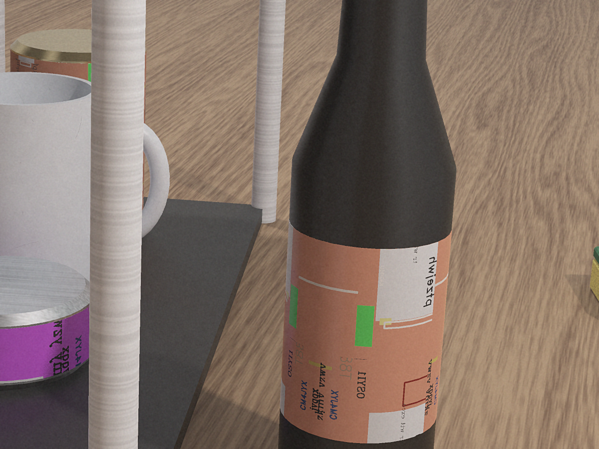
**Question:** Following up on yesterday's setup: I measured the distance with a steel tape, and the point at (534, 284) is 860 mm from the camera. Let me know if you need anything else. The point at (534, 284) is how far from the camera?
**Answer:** The scene depth at the point at (534, 284) is 860 mm.

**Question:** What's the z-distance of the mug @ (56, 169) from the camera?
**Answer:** The camera is separated from the mug @ (56, 169) by 756 mm.

